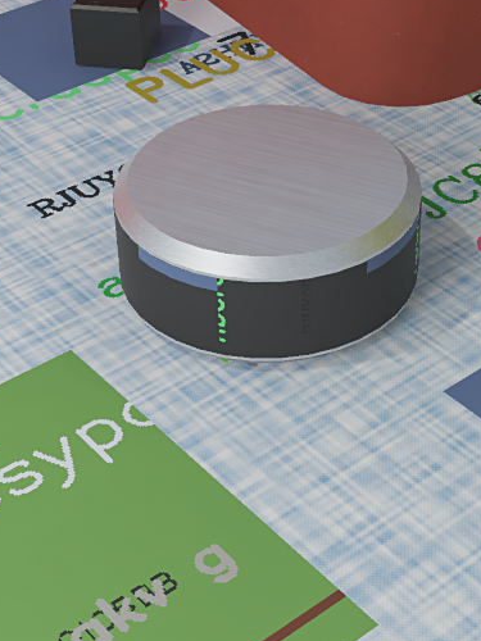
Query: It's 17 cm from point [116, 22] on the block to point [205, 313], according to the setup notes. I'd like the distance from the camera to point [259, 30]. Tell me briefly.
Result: That's 52.9 cm.
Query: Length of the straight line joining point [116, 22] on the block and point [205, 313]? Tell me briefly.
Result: You said it's 17 cm.
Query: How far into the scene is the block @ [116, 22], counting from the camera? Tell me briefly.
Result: Depth: 50.3 cm.
